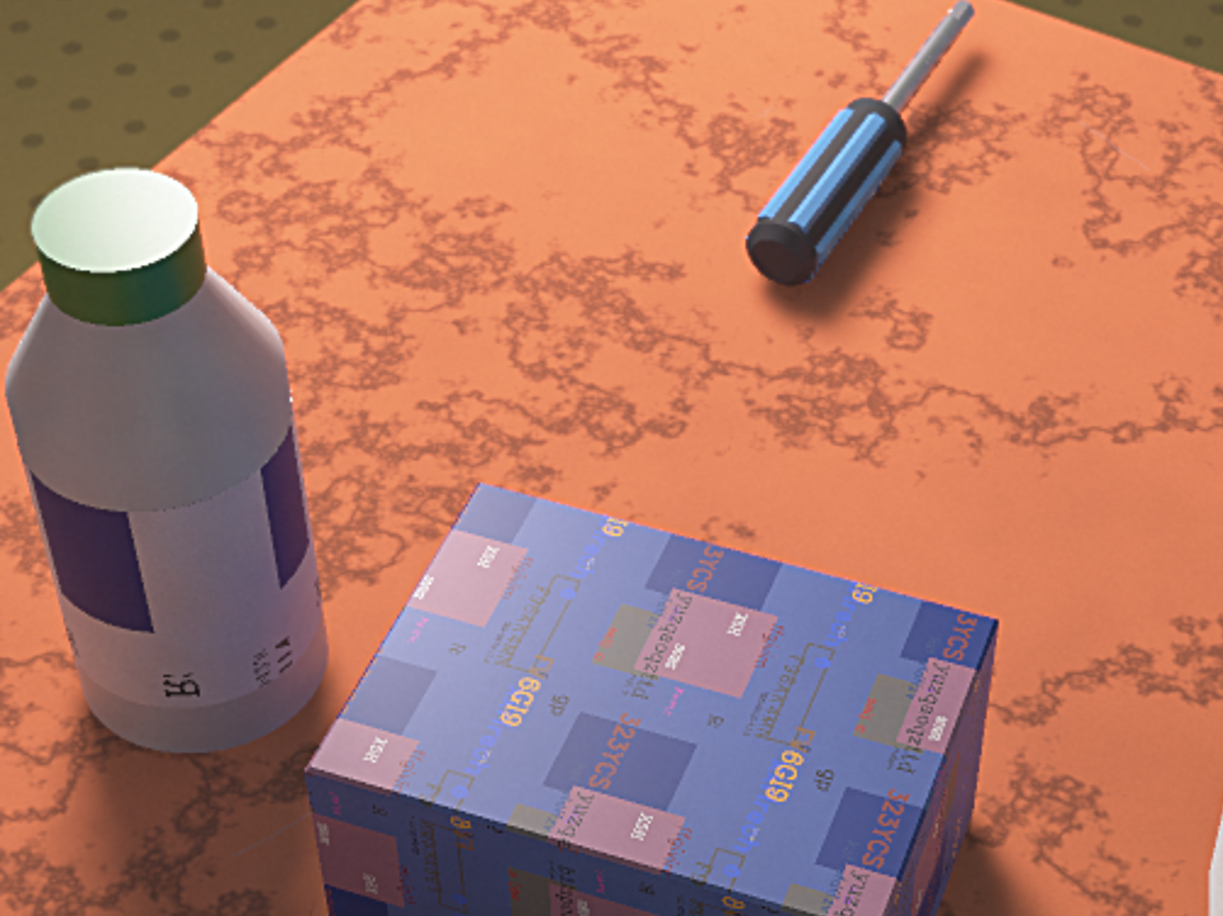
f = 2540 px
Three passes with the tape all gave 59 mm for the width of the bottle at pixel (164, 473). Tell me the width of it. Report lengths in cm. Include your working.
Actual size = 5.9 cm (from the question)
There's nothing to calculate: the width is 5.9 cm.
